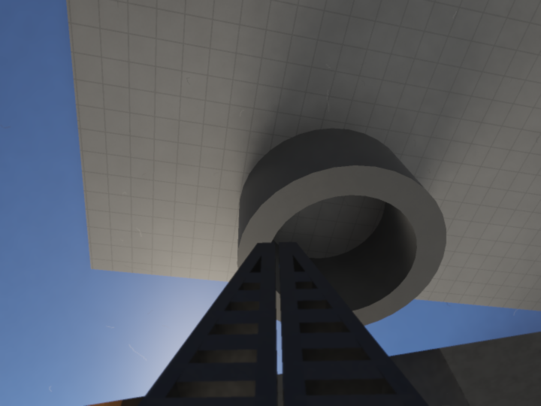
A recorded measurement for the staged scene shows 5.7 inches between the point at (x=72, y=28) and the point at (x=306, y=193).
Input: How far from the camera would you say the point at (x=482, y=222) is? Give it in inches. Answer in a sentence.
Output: The camera is 10.2 inches from the point at (x=482, y=222).
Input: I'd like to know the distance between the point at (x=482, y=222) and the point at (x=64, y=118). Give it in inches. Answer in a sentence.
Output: I get 11.2 inches.
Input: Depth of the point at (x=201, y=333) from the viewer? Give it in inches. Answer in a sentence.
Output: That's 2.8 inches.
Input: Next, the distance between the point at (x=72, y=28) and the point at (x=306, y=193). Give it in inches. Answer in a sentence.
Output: No need to estimate: it's 5.7 inches.
